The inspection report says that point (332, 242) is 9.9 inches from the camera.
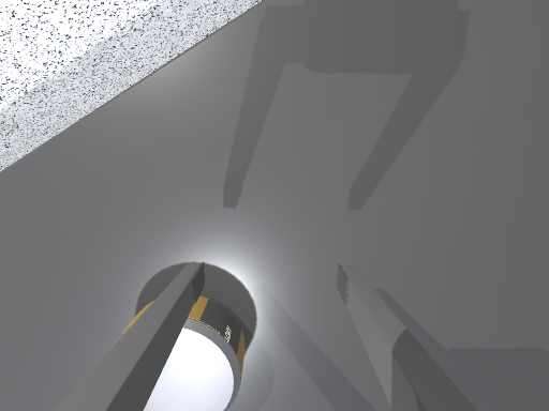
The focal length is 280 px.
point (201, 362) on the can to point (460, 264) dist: 9.6 inches
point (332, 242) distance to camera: 9.9 inches
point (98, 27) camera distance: 31.6 inches
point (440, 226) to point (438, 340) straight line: 4.6 inches
